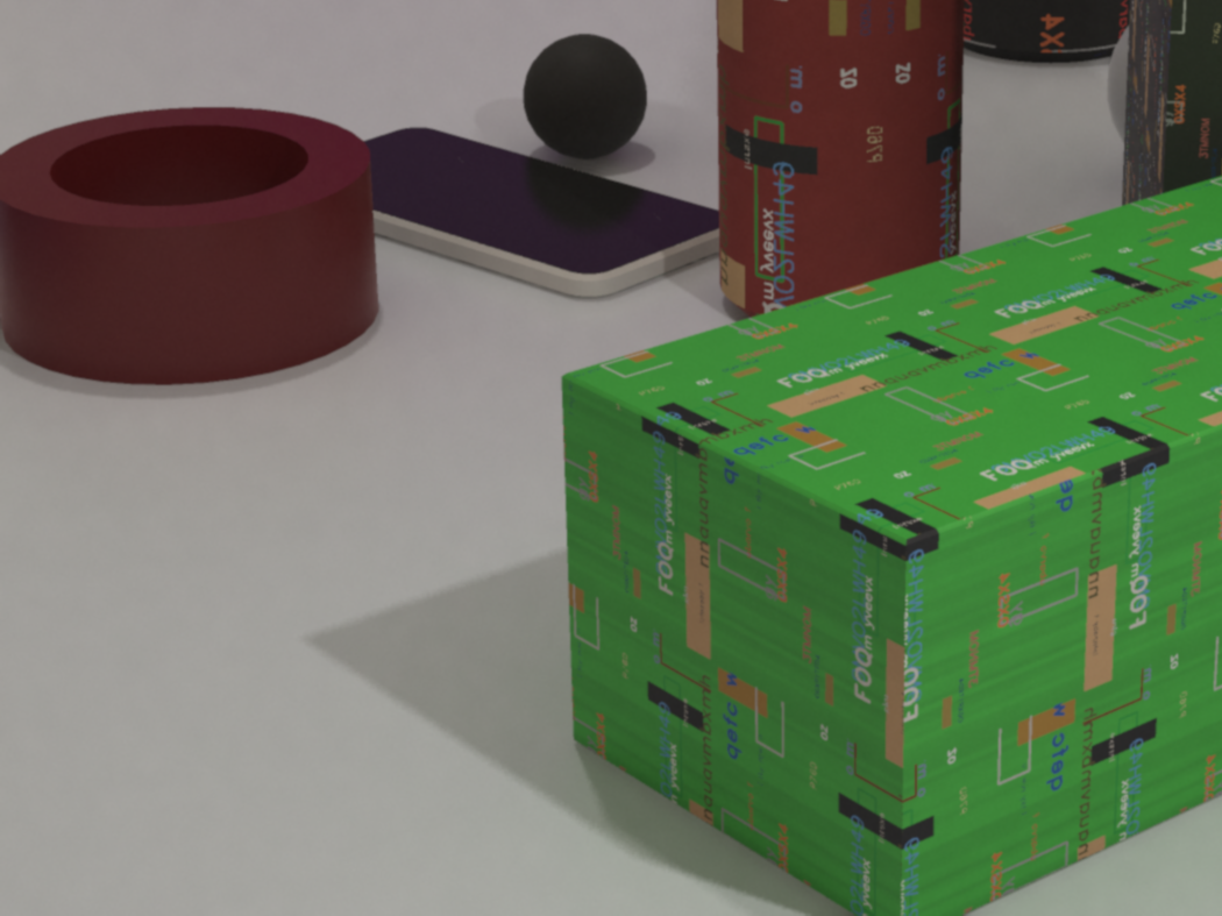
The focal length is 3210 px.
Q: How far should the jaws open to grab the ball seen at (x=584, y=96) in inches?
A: 1.6 inches
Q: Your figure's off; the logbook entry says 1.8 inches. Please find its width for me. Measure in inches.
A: 1.8 inches
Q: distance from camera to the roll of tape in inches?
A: 39.5 inches
